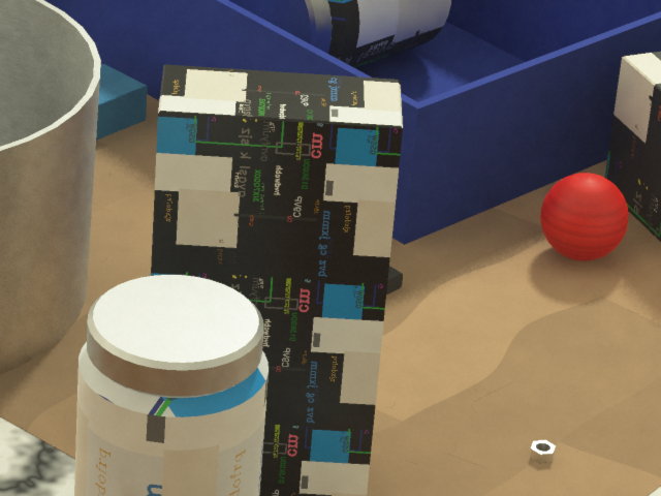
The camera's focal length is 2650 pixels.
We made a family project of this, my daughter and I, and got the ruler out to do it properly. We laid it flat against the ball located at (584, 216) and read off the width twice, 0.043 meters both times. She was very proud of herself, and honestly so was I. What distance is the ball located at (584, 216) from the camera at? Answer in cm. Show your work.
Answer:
Physical size = 4.3 cm (from the question)
Opposite edges: (547, 241), (620, 193)
Size in the image = sqrt((620 - 547)^2 + (241 - 193)^2) = 87 px
Distance from the camera = focal length * physical size / size in the image = 2650 * 4.3 / 87 = 131.0 cm
